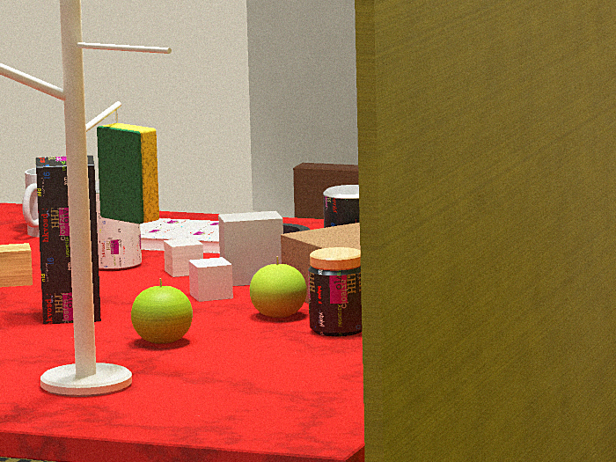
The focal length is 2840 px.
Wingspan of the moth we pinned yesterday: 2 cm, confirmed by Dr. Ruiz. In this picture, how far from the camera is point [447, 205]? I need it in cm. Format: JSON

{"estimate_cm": 299}

